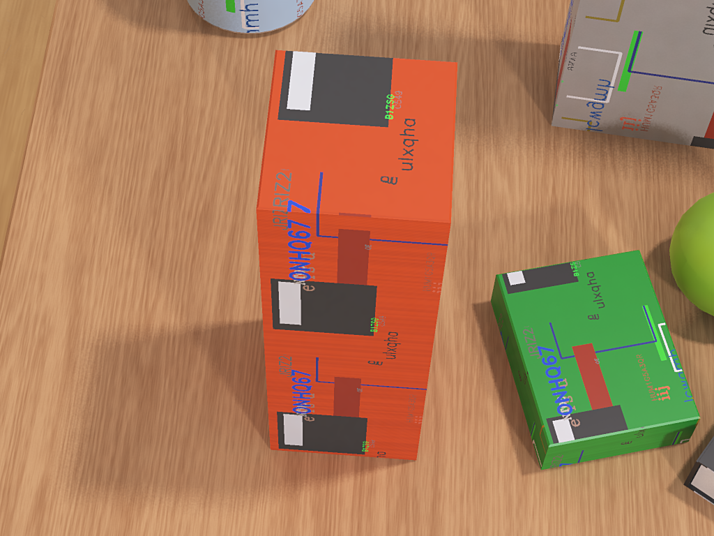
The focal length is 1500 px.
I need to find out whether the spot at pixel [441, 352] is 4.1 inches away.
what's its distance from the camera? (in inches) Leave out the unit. 27.8
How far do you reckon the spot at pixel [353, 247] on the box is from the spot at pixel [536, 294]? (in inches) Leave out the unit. 7.4
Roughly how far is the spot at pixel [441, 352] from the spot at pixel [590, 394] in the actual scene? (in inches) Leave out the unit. 3
